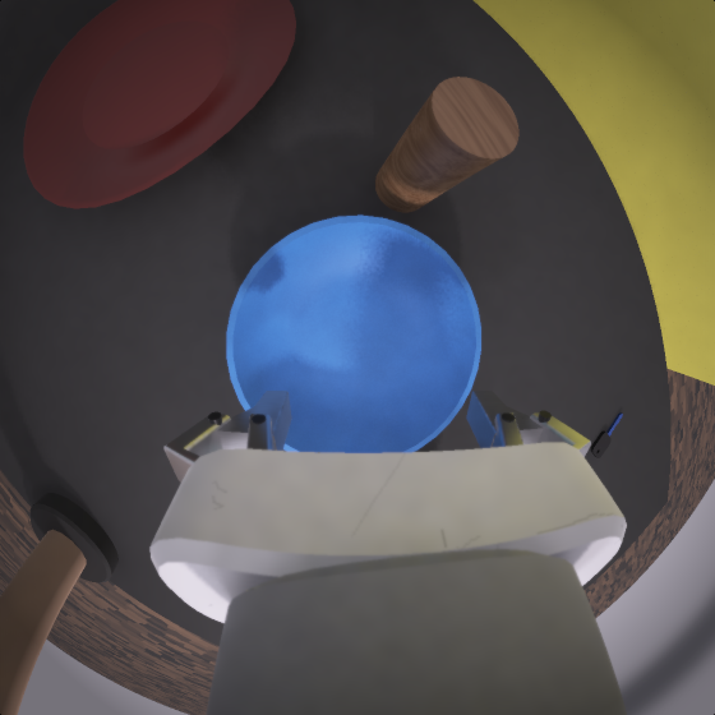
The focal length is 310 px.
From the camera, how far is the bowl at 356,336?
The depth is 6.1 inches.
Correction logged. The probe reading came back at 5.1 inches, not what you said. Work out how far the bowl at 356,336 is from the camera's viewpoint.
5.1 inches, going by the figure you gave.
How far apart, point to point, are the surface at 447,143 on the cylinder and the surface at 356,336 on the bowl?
It comes to 3.3 inches.
